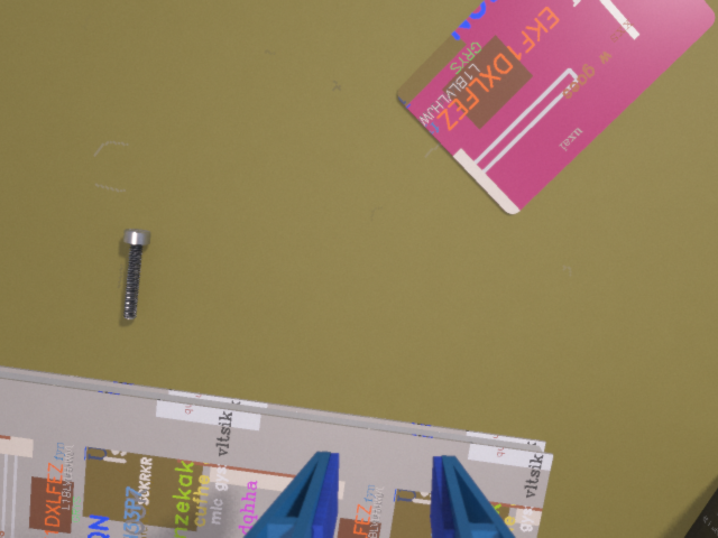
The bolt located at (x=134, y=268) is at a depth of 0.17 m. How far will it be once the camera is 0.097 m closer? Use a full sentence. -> It works out to 0.073 m.
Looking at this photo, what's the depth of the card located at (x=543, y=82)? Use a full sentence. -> The card located at (x=543, y=82) sits 0.156 m from the camera.
